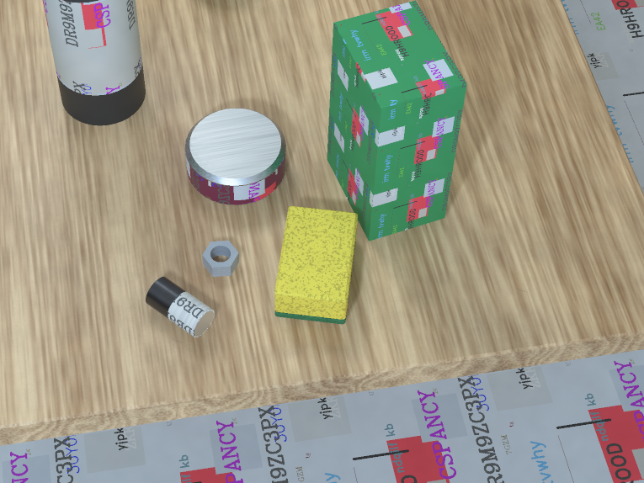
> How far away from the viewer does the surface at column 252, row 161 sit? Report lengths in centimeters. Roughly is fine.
Roughly 113 cm
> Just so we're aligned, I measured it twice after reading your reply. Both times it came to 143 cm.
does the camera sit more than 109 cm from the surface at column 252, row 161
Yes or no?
Yes
